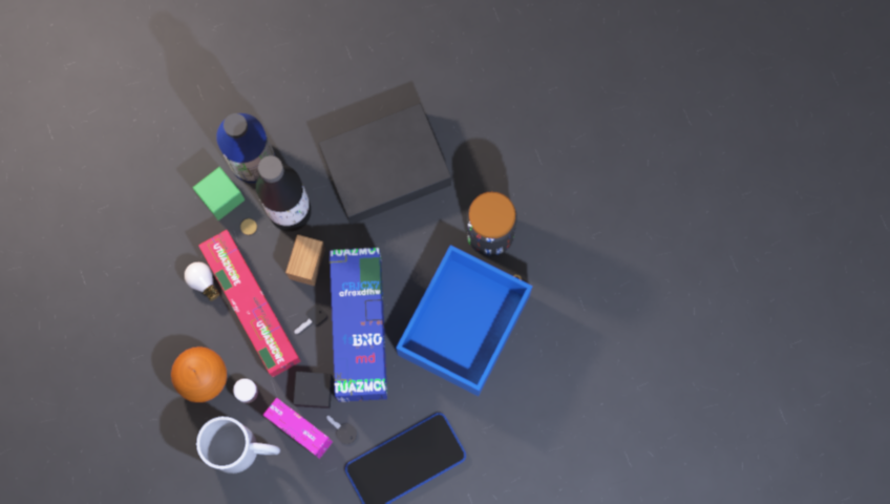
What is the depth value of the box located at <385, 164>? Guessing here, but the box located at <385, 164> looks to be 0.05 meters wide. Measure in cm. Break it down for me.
Actual size: about 15.4 cm
Opposite edges: (333, 183), (437, 143)
Size in the image = sqrt((437 - 333)^2 + (183 - 143)^2) = 111 px
Focal length: about 1520 px
Depth = focal length * actual size / size in the image = 1520 * 15.4 / 111 = 210.9 cm
